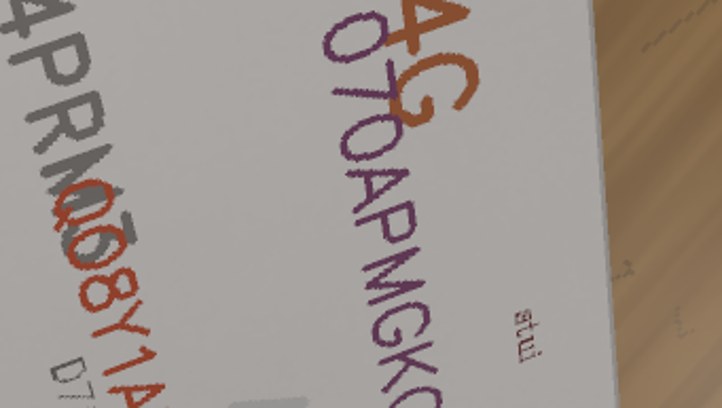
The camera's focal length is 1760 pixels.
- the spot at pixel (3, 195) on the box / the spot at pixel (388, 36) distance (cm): 2.7
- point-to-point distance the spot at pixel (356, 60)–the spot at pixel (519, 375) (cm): 3.2
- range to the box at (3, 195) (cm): 10.8
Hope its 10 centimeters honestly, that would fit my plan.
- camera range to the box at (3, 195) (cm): 10.8
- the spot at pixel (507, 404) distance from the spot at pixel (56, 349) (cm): 3.7
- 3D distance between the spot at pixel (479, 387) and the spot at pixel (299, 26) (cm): 3.6
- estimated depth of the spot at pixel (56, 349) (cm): 11.5
